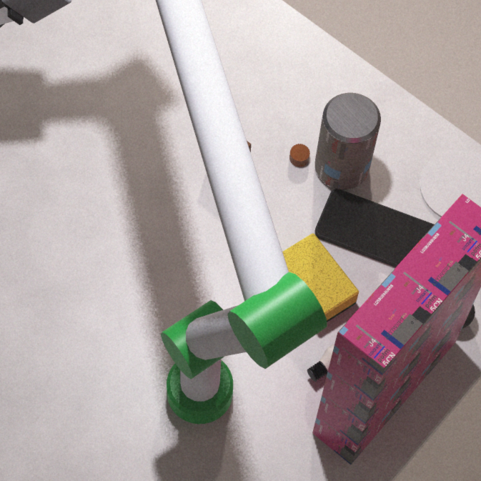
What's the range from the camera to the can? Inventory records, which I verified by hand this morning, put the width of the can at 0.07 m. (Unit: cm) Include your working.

Real span = 7.0 cm (from the question)
Opposite edges: (319, 135), (374, 146)
Span in the image = √((374 - 319)² + (146 - 135)²) = 56 px
Focal length ≈ 1420 px
Depth = focal length × real span / span in the image = 1420 × 7.0 / 56 = 177.5 cm
